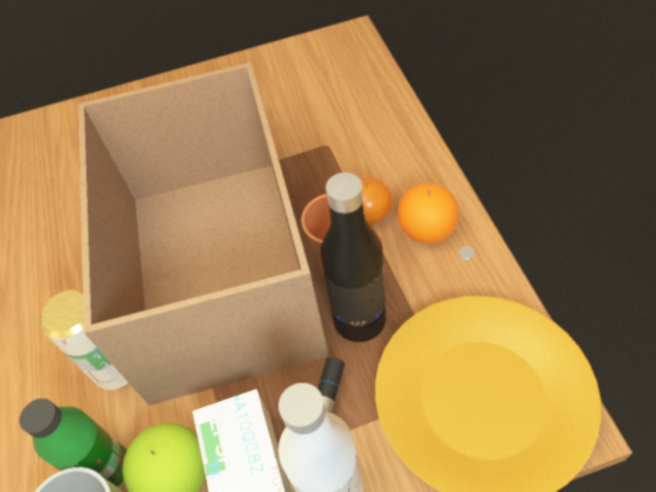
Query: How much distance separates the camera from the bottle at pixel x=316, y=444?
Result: It's 44.9 cm away.
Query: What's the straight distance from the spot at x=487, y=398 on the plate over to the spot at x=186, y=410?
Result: Around 31.5 cm, point to point.
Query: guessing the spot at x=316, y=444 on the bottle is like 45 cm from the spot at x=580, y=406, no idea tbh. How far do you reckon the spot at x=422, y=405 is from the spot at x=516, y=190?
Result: About 129 cm apart.
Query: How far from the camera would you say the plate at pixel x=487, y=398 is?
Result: It's about 64.6 cm away.
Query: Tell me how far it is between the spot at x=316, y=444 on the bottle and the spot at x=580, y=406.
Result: Roughly 30.8 cm.
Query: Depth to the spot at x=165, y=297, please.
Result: Estimated at 75.5 cm.
